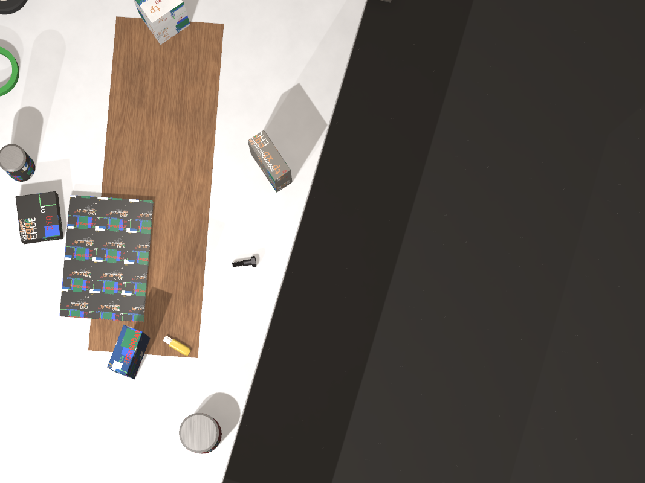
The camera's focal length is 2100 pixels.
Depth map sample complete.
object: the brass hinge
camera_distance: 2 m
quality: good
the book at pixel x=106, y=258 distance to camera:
4 m.
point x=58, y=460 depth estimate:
3.98 m.
